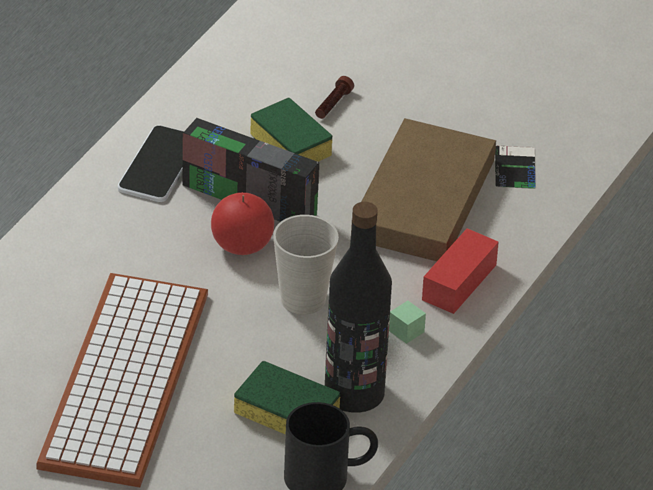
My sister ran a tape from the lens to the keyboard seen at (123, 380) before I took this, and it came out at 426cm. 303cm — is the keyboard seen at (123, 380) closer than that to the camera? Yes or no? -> no
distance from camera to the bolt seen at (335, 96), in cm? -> 470cm
